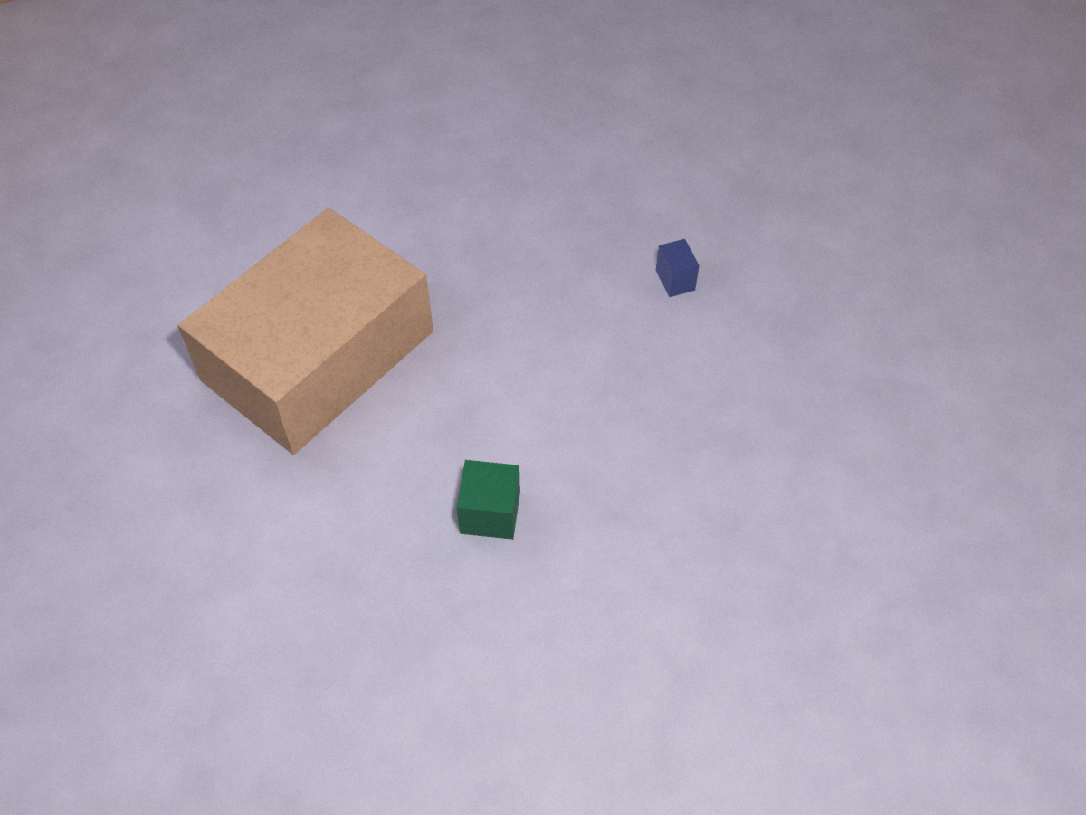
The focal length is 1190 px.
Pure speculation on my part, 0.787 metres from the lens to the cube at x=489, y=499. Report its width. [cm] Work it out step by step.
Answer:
Distance ≈ 107.6 cm
Endpoints: (458, 496), (517, 502)
Size in pixels = √((517 - 458)² + (502 - 496)²) = 59 px
Real size = distance × size in pixels / focal length = 107.6 × 59 / 1190 = 5.3 cm
